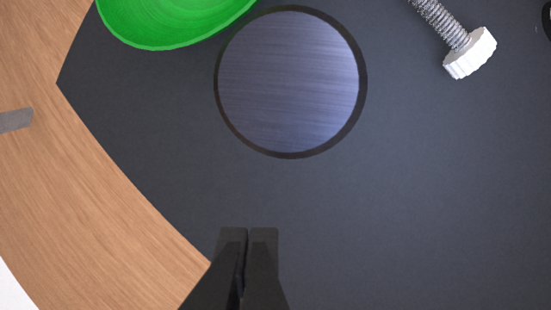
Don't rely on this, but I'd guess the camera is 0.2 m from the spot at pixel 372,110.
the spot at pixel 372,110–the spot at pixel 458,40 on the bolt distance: 0.092 m
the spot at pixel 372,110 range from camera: 0.216 m
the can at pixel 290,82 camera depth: 0.106 m
